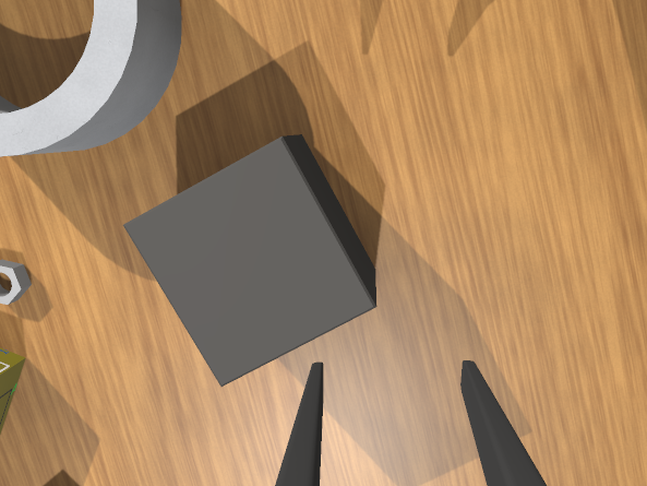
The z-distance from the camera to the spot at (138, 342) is 28 cm.
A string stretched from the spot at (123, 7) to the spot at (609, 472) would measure 27 cm.
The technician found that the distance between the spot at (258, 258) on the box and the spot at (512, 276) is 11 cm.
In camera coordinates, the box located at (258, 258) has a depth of 20 cm.
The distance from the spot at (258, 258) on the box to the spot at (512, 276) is 11 cm.
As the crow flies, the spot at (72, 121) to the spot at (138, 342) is 10 cm.
